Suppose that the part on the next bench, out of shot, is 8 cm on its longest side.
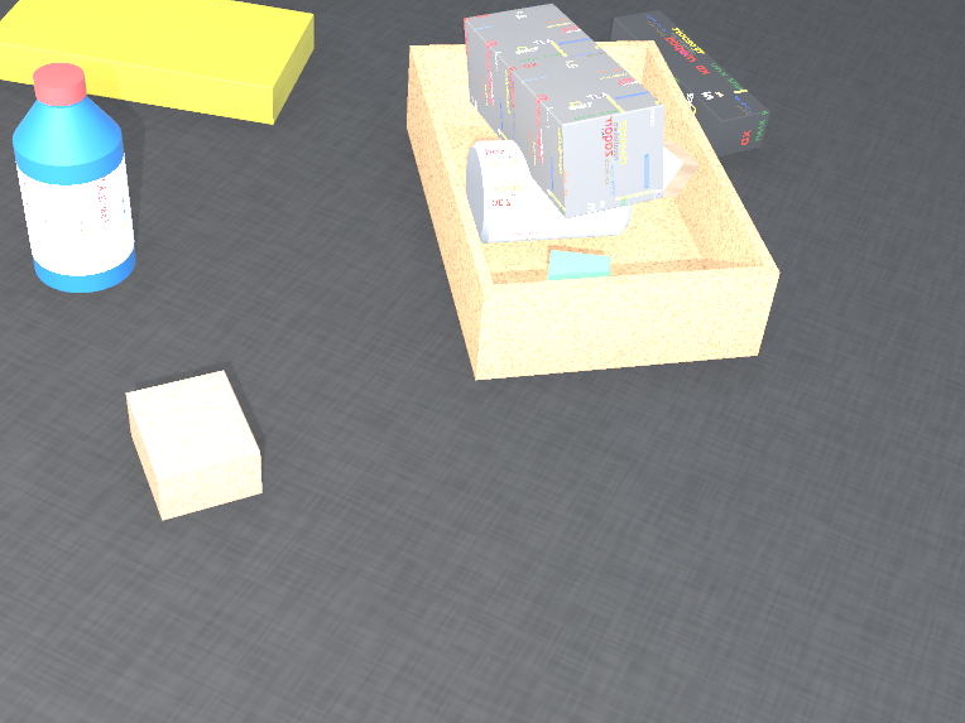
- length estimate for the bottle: 15 cm.
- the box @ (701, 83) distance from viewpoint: 117 cm.
